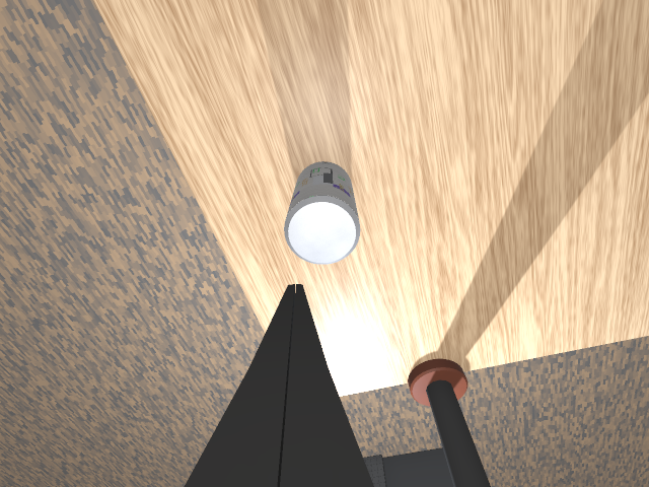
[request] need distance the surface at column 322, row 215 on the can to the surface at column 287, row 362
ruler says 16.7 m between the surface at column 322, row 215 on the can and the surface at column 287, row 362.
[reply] That 16.7 m doesn't fit this picture. I'd estimate 16.7 centimeters.
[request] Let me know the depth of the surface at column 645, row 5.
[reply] I'd say 30.6 centimeters.
